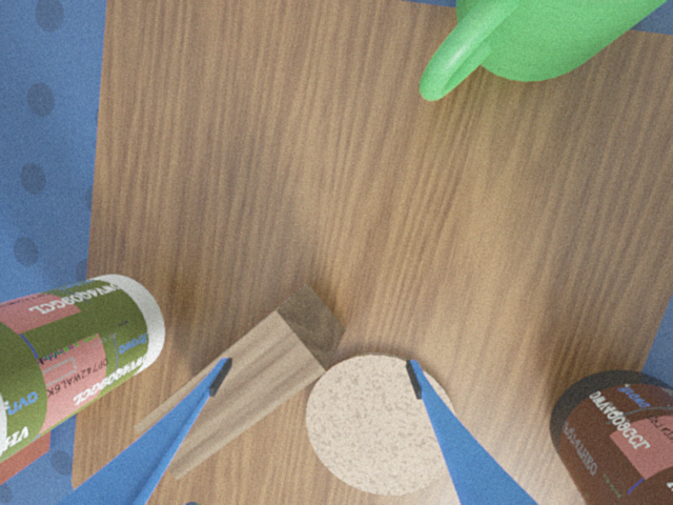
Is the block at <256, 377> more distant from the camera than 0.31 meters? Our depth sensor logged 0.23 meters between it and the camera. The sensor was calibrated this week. No
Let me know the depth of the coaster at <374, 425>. ~0.29 meters
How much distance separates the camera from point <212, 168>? ~0.29 meters
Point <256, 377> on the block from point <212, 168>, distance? ~0.16 meters
